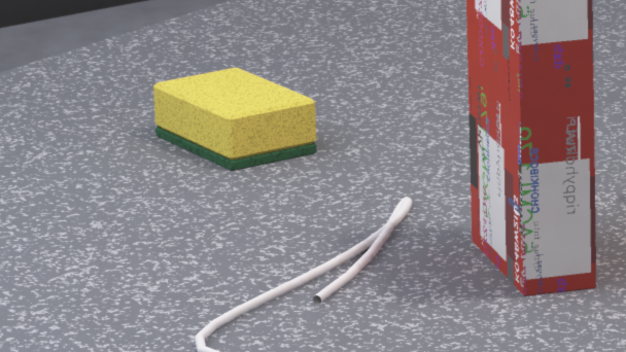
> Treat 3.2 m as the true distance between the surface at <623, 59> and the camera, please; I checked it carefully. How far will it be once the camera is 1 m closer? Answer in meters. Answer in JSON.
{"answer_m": 2.2}
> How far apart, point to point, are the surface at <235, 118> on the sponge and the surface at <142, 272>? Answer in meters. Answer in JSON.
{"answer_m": 0.25}
